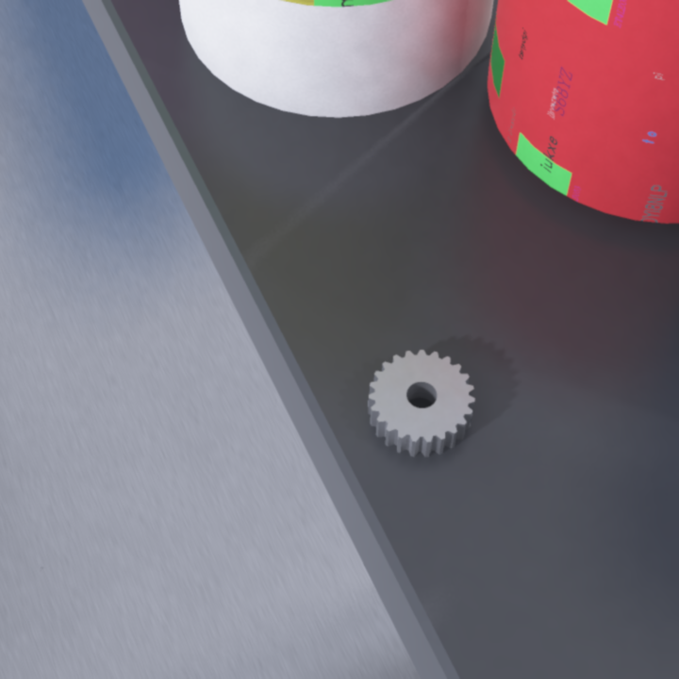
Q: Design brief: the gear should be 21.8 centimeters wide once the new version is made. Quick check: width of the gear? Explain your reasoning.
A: Distance from the camera: about 30.8 cm
Edge pixels: (368, 398), (473, 408)
Size in pixels = sqrt((473 - 368)^2 + (408 - 398)^2) = 105 px
Focal length: about 1360 px
True size = distance from the camera * size in pixels / focal length = 30.8 * 105 / 1360 = 2.4 cm
